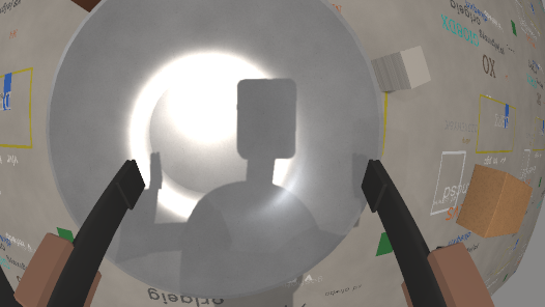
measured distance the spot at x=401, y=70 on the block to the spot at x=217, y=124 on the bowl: 12 cm
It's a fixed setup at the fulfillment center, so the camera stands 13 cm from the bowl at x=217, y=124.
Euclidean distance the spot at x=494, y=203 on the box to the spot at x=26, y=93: 44 cm
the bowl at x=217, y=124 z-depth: 13 cm
